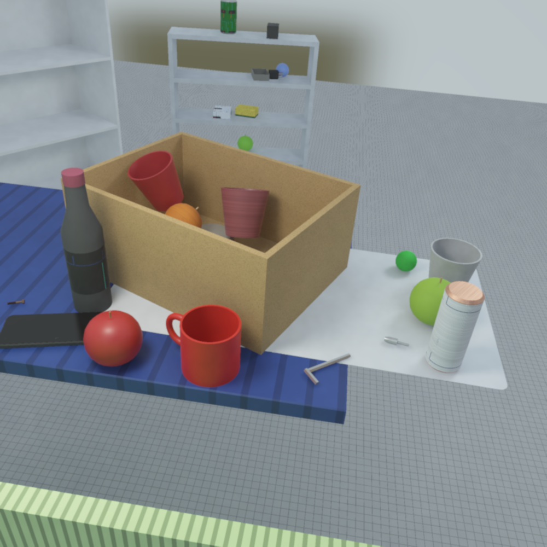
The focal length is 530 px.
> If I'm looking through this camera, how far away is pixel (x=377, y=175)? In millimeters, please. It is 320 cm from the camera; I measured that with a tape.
3200 millimeters
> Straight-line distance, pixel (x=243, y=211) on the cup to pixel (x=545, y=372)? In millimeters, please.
~1424 millimeters
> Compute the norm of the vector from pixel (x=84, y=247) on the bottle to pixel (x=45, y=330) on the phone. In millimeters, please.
~140 millimeters
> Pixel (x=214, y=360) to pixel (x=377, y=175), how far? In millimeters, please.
~2690 millimeters
